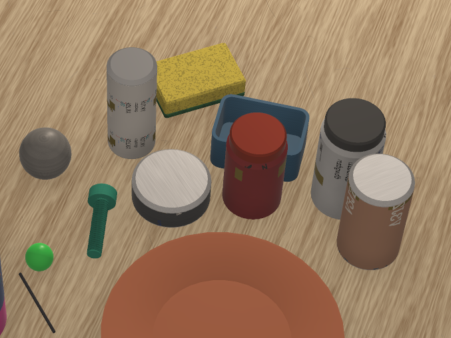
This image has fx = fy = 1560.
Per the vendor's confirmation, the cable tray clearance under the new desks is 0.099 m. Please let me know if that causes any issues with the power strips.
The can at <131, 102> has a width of 0.05 m.
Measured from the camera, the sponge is 1.76 m away.
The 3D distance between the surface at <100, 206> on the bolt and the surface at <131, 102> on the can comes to 0.12 m.
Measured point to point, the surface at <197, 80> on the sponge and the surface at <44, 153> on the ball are 0.21 m apart.
